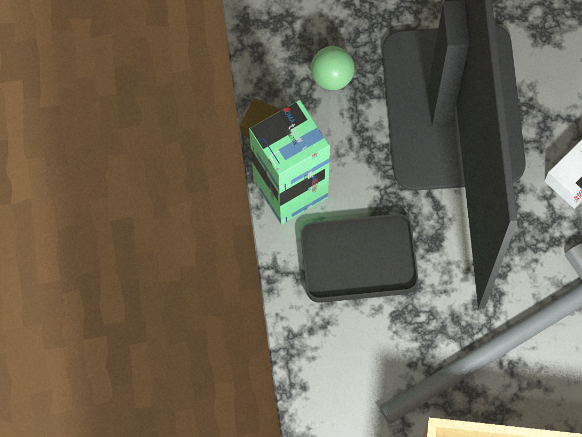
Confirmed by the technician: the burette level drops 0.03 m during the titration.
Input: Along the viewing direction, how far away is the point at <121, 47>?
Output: Depth: 3.23 m.
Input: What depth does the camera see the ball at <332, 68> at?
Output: Looks like 2.31 m.
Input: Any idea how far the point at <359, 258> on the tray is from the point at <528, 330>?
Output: Roughly 0.23 m.
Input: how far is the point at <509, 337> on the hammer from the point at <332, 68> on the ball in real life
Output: They're about 0.41 m apart.
